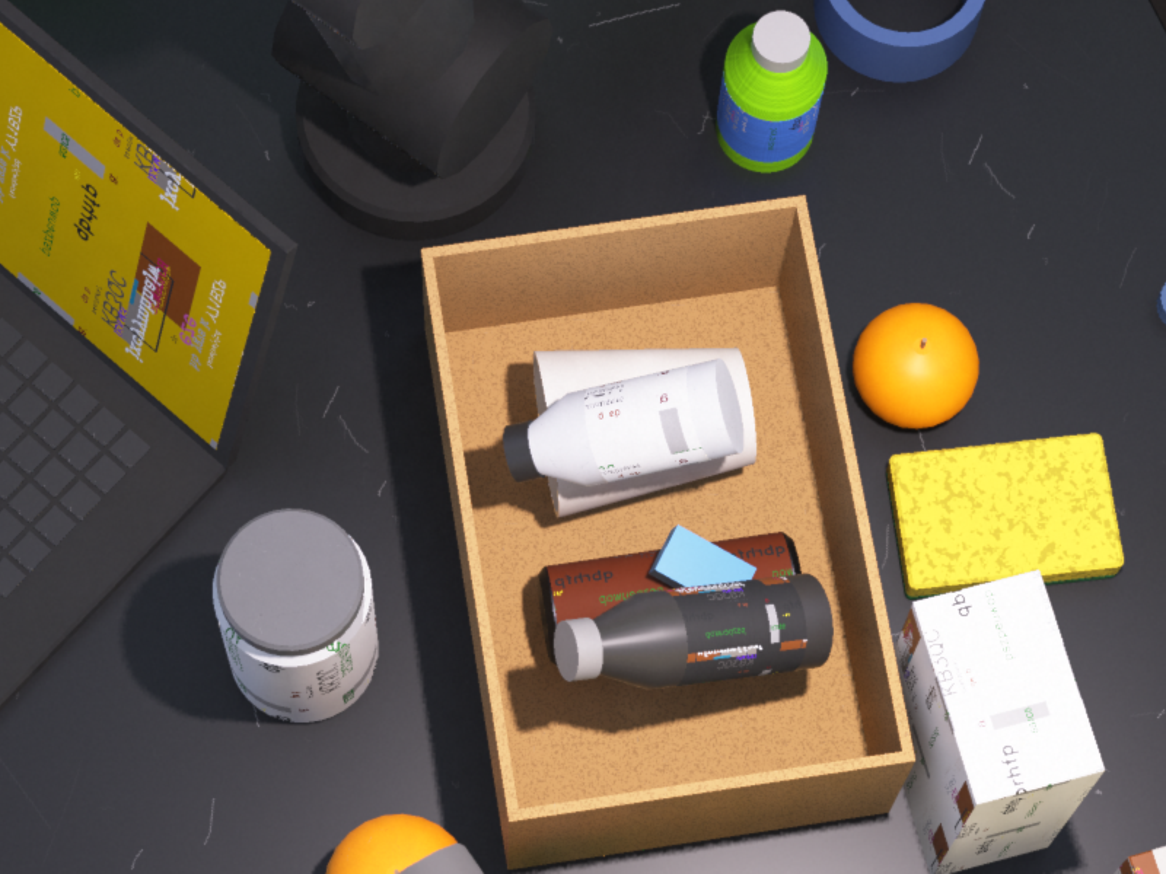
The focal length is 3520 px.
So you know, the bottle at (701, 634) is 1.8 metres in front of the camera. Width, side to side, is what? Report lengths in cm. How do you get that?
Distance from the camera = 180.0 cm (from the question)
Opposite edges: (687, 588), (699, 682)
Size in pixels = sqrt((699 - 687)^2 + (682 - 588)^2) = 95 px
Real size = distance from the camera * size in pixels / focal length = 180.0 * 95 / 3520 = 4.9 cm
